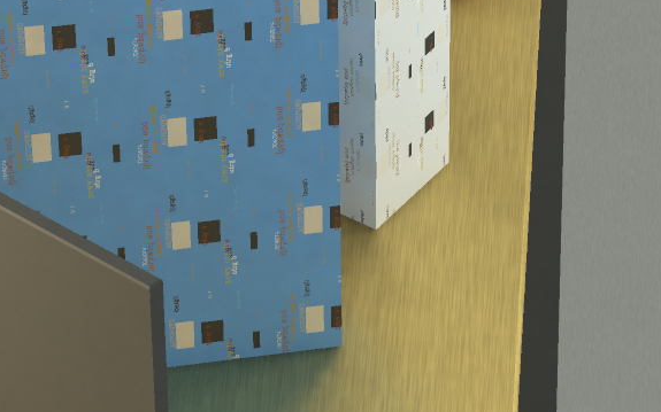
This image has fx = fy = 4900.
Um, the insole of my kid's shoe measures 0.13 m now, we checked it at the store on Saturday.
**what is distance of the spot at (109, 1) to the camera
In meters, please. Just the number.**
2.45

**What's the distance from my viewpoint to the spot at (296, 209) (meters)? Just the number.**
2.56

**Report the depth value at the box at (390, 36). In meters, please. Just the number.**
2.63

